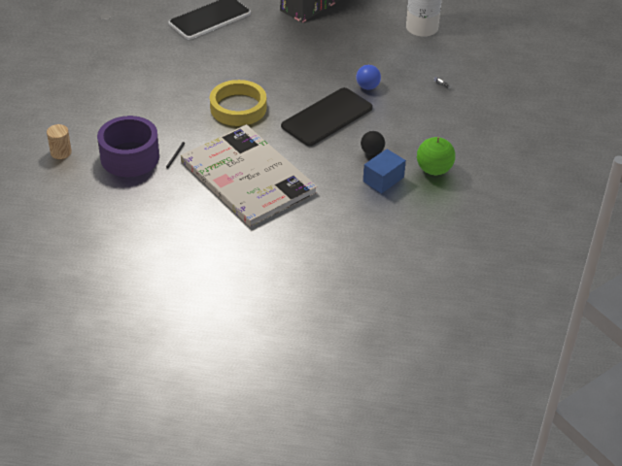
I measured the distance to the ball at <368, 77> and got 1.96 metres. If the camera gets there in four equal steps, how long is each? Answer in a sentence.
That comes to 0.49 metres.
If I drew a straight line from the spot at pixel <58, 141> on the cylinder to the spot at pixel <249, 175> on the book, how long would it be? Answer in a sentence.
The Euclidean distance from the spot at pixel <58, 141> on the cylinder to the spot at pixel <249, 175> on the book measures 0.31 metres.
